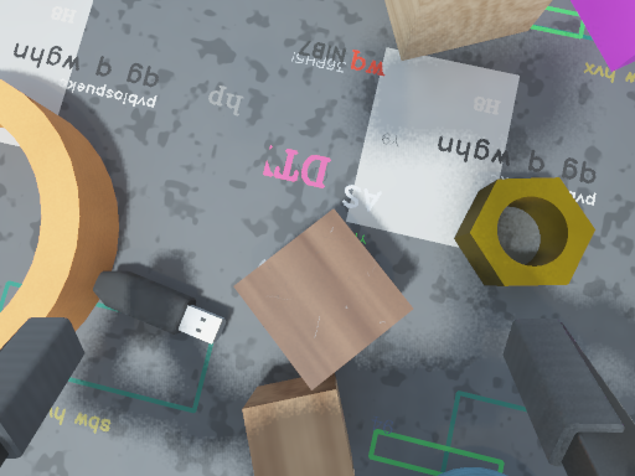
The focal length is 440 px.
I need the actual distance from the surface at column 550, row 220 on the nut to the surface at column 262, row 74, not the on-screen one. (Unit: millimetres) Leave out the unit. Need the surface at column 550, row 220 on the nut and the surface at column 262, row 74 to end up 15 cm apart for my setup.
108
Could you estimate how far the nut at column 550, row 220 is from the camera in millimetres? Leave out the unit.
138
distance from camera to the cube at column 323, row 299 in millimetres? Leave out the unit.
112
